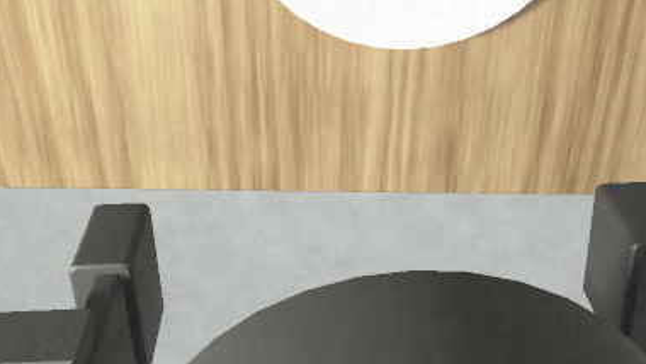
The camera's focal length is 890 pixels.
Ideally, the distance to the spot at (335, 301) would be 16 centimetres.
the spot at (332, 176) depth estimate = 52.5 centimetres.
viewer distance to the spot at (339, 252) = 145.8 centimetres.
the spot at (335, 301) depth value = 9.1 centimetres.
